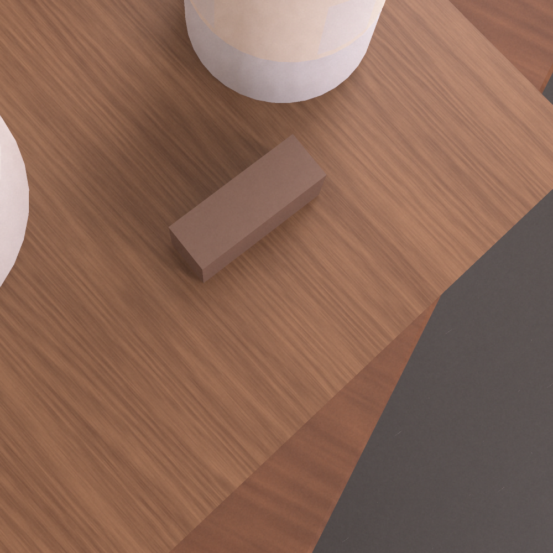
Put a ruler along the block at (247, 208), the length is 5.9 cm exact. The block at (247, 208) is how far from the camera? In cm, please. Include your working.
True size = 5.9 cm (your figure)
Edges: (183, 257), (312, 158)
Apparent size = √((312 - 183)² + (257 - 158)²) = 163 px
Focal length ≈ 960 px
Distance from the camera = focal length × true size / apparent size = 960 × 5.9 / 163 = 34.7 cm
